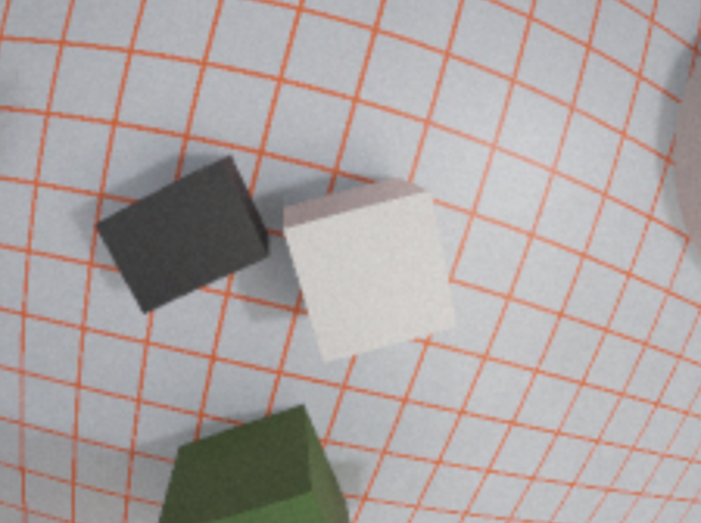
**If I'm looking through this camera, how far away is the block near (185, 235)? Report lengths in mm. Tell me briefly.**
The depth of the block near (185, 235) is 131 mm.

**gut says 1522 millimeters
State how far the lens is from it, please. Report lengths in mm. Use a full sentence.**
The range from the camera to the block near (185, 235) is 131 mm.

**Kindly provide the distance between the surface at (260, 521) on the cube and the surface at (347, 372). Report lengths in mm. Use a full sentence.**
Measured point to point, the surface at (260, 521) on the cube and the surface at (347, 372) are 61 mm apart.

